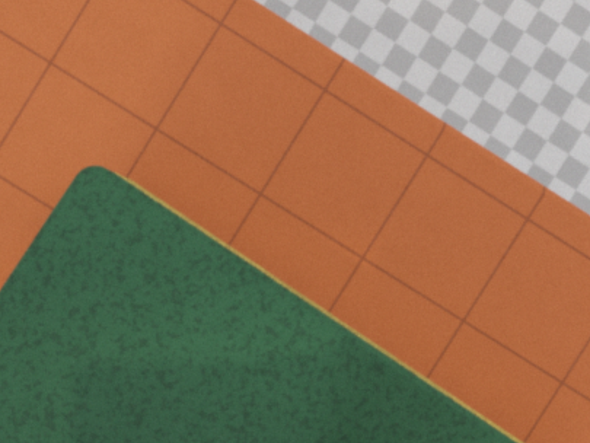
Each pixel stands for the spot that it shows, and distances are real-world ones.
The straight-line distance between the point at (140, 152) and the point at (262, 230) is 30mm.
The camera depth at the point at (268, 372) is 108mm.
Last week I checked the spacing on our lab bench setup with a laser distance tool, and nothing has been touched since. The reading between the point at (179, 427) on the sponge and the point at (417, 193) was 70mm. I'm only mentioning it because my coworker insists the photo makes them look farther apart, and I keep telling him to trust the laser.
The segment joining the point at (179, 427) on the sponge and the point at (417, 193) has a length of 70mm.
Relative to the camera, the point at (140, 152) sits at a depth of 138mm.
